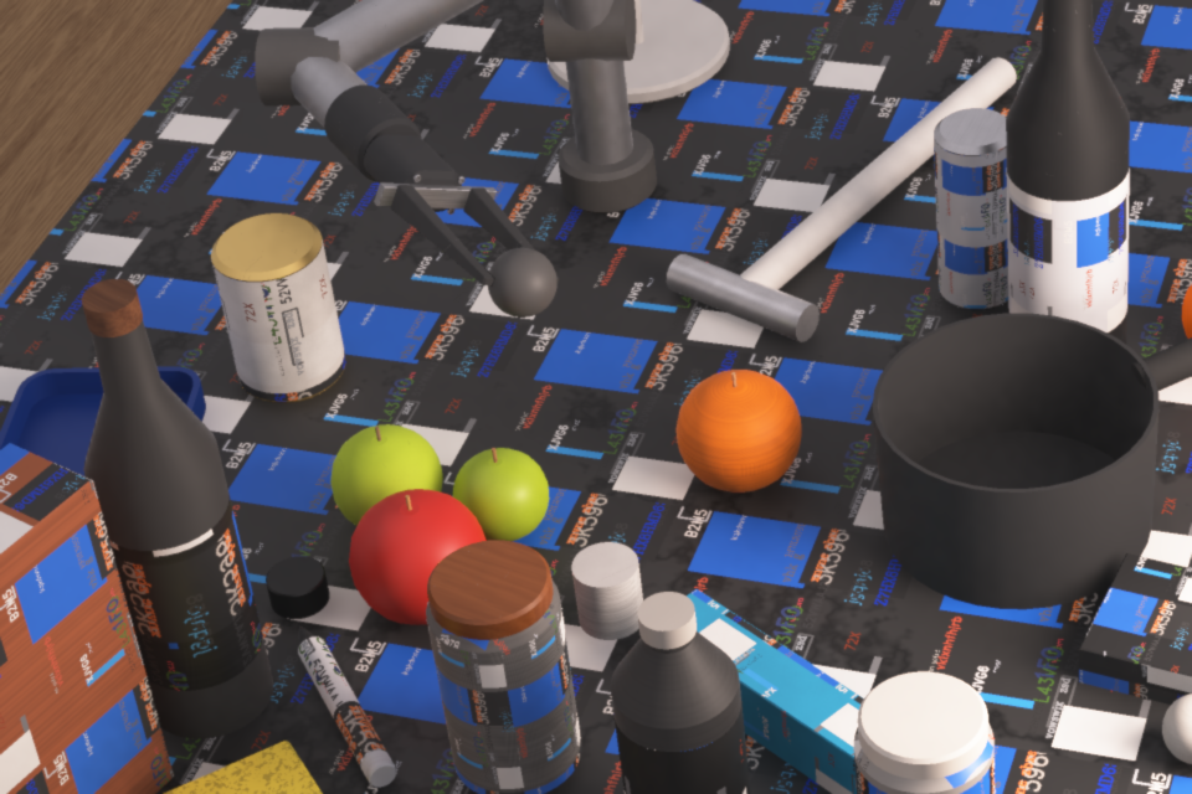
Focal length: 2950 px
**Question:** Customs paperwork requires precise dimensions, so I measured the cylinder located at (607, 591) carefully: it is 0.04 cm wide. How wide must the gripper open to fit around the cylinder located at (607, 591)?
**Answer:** That 0.04 cm doesn't fit this picture. I'd estimate 0.04 m.

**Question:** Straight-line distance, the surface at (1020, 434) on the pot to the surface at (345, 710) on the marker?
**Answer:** About 0.47 m

